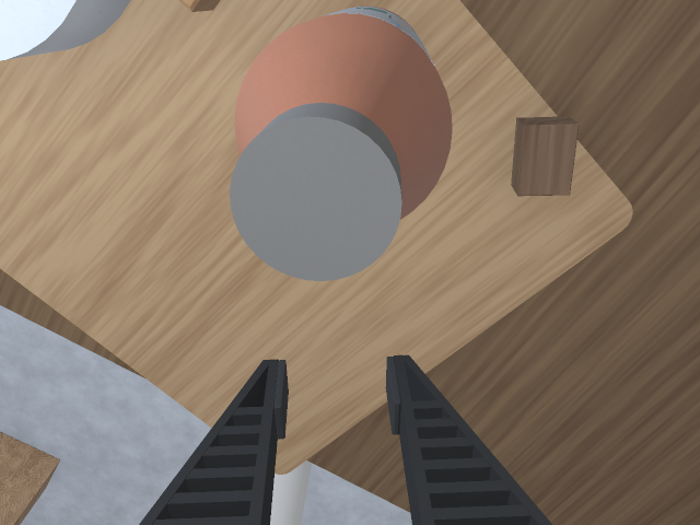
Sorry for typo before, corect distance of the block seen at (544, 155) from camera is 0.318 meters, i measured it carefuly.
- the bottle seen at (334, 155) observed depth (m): 0.118
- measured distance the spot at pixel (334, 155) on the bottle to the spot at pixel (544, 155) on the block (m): 0.233
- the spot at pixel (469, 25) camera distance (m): 0.312
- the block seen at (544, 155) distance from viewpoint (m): 0.318
